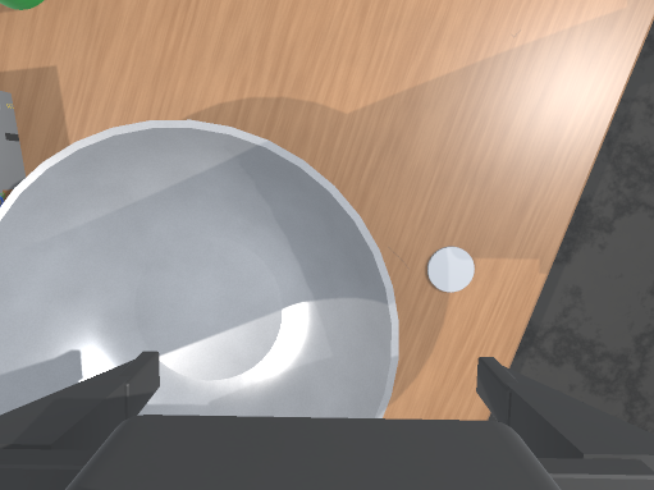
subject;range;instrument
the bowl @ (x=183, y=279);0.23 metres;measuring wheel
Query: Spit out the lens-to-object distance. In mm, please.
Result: 230 millimeters
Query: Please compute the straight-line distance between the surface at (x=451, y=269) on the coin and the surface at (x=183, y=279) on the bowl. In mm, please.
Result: 134 millimeters
